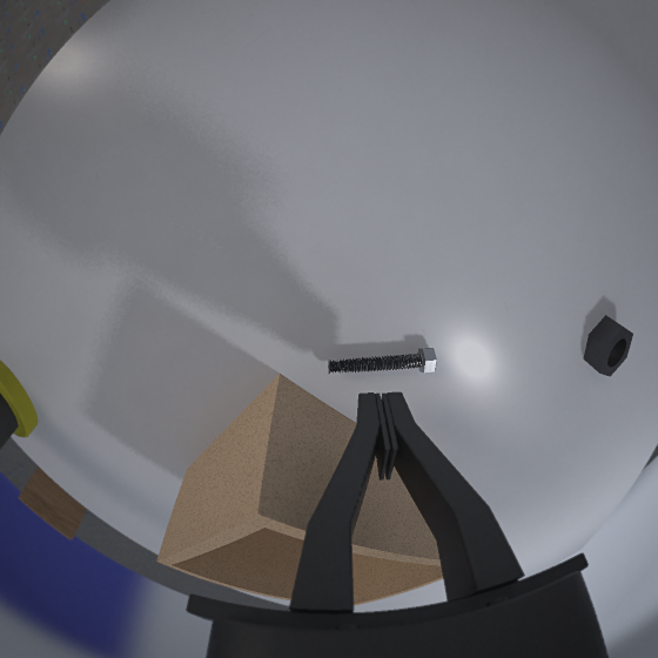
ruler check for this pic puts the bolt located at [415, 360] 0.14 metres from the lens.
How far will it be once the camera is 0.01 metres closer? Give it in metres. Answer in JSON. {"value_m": 0.13}
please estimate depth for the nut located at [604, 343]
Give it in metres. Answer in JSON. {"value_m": 0.134}
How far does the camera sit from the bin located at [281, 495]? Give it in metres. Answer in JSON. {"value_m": 0.091}
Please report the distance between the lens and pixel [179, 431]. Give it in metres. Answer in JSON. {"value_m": 0.17}
